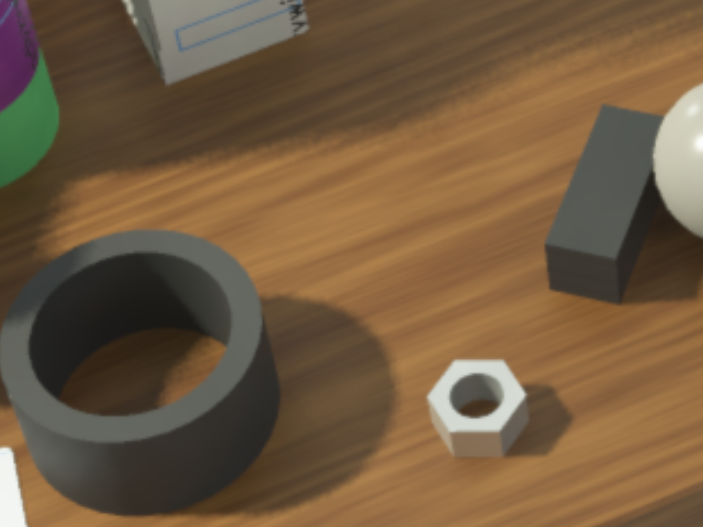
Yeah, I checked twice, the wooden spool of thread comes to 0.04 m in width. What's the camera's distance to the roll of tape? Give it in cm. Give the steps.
True span ≈ 9.6 cm
Endpoints: (13, 409), (268, 336)
Span in the image = √((268 − 13)² + (409 − 336)²) = 265 px
Focal length ≈ 2730 px
Depth = focal length × true span / span in the image = 2730 × 9.6 / 265 = 98.9 cm
